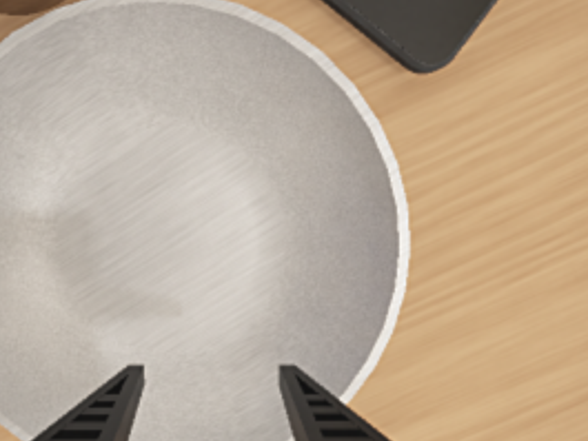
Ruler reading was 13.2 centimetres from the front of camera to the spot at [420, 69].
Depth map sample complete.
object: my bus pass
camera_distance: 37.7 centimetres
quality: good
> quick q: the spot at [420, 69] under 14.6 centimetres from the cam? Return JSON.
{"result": true}
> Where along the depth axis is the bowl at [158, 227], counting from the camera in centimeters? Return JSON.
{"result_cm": 12.7}
